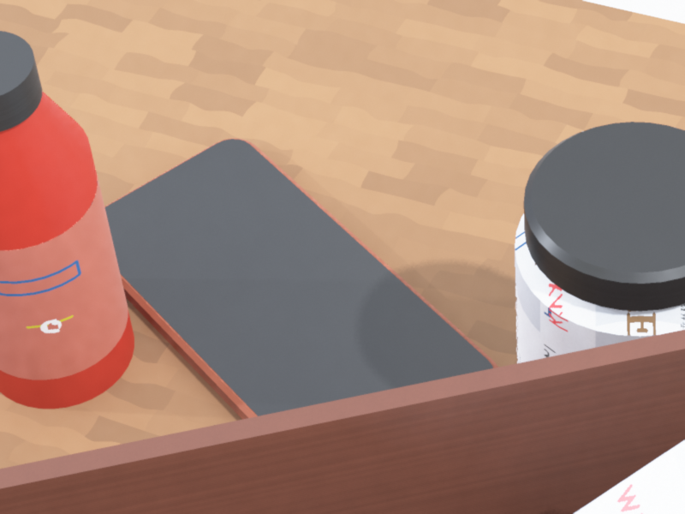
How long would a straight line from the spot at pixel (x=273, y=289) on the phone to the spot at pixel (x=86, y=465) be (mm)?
193 millimeters.
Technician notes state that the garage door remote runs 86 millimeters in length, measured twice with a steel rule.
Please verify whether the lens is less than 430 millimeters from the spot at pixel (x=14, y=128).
No.
